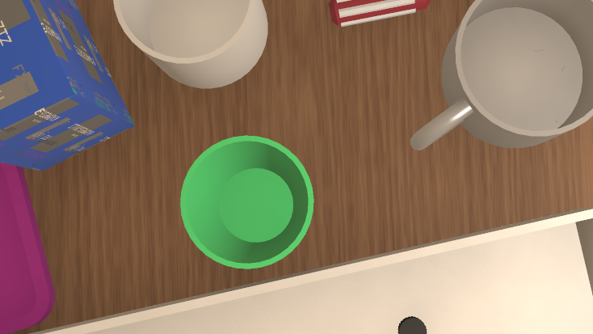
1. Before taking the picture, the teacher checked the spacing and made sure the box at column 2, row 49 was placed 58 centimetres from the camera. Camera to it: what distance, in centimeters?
58 centimeters
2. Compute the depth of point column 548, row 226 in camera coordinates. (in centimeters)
65.5 centimeters
